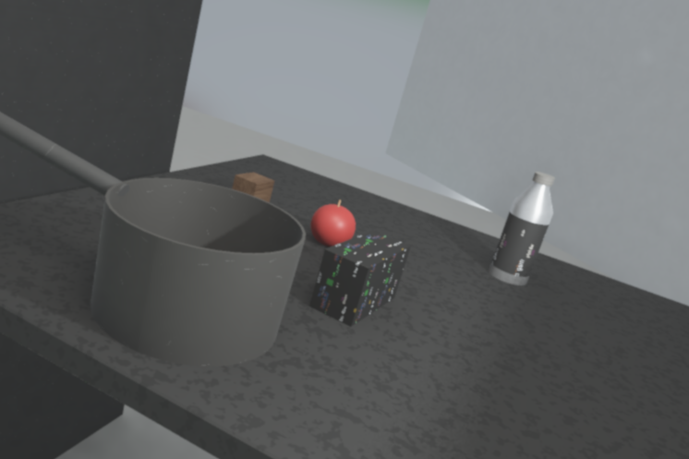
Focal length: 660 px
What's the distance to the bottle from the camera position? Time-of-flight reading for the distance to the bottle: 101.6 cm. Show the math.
Distance from the camera ≈ 101.6 cm (given)
So the depth is 101.6 cm.
